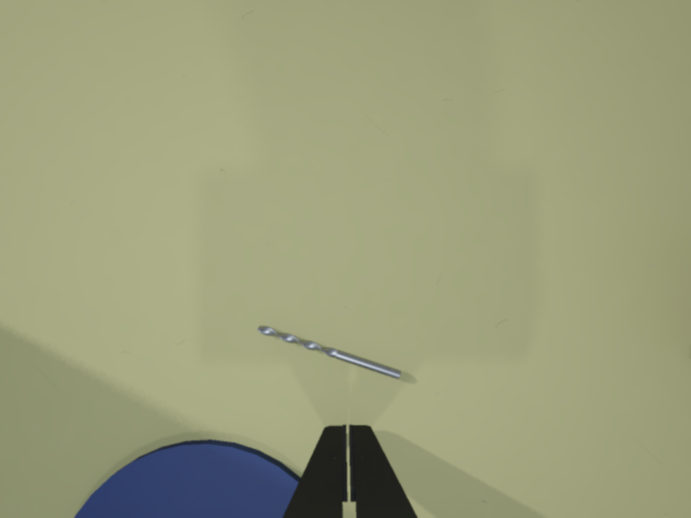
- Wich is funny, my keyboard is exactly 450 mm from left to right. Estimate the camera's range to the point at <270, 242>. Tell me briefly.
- About 141 mm from the camera.
